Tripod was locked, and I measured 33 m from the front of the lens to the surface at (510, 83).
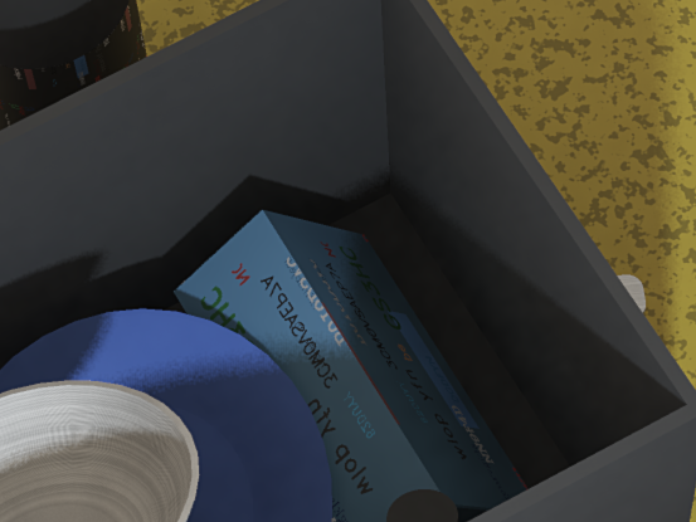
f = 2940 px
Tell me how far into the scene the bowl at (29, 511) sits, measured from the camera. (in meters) approximately 1.25 m
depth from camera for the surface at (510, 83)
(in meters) I think there's been a mix-up: it looks like 1.5 m, not 33 m.
